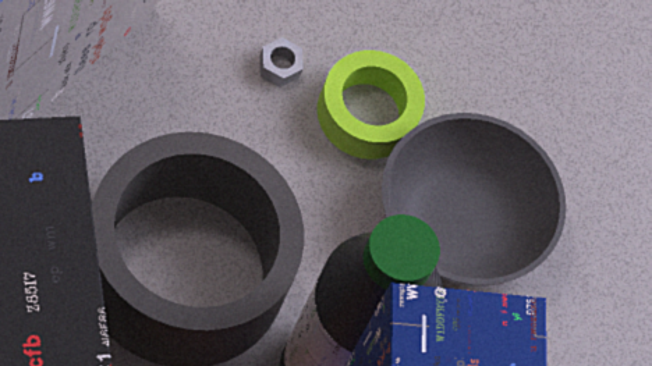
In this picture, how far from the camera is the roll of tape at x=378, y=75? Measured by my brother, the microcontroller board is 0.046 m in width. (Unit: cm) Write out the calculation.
True span ≈ 5.3 cm
Endpoints: (332, 142), (405, 62)
Span in the image = √((405 − 332)² + (142 − 62)²) = 108 px
Focal length ≈ 2680 px
Distance from the camera = focal length × true span ÷ span in the image = 2680 × 5.3 ÷ 108 = 131.5 cm
